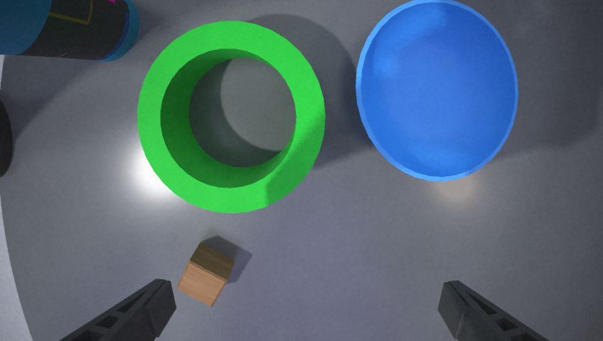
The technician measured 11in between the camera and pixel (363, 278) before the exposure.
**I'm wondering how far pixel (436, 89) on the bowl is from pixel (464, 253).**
6.5in

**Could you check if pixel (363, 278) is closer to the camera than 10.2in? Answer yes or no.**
no

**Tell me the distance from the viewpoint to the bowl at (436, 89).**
9.1in from the camera.

